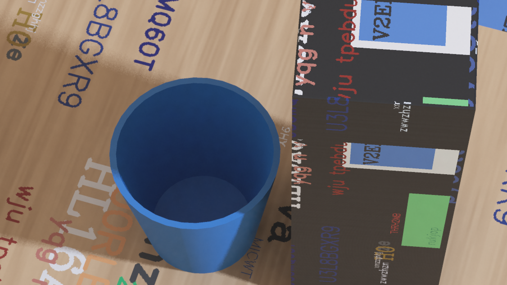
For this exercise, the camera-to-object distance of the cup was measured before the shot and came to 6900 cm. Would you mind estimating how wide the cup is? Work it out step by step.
6900 cm can't be right, so I'll go by the picture.
Depth ≈ 75.4 cm
Edge pixels: (132, 212), (275, 126)
Size in the image = √((275 − 132)² + (212 − 126)²) = 167 px
Focal length ≈ 1670 px
Physical size = depth × size in the image / focal length = 75.4 × 167 / 1670 = 7.5 cm
